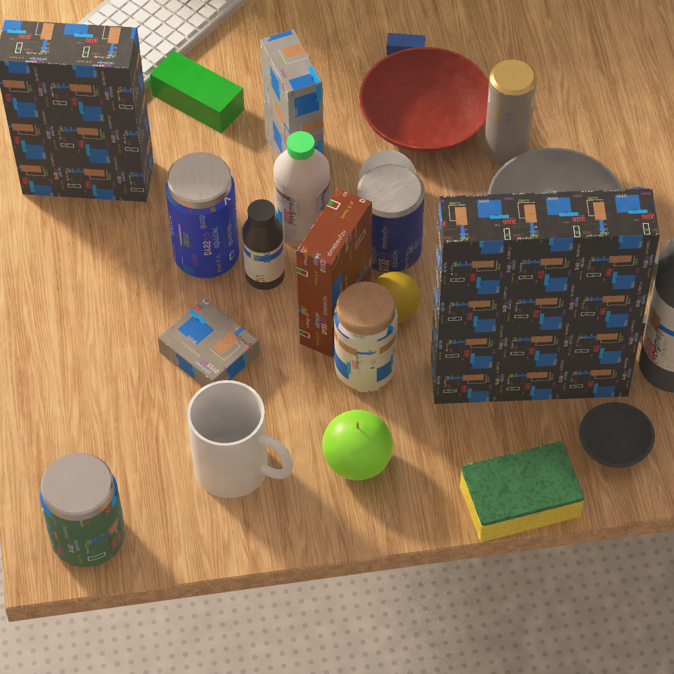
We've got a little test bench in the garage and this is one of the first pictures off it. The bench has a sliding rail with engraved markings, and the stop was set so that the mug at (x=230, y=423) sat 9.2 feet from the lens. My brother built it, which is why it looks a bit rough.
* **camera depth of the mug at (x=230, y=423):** 9.2 feet
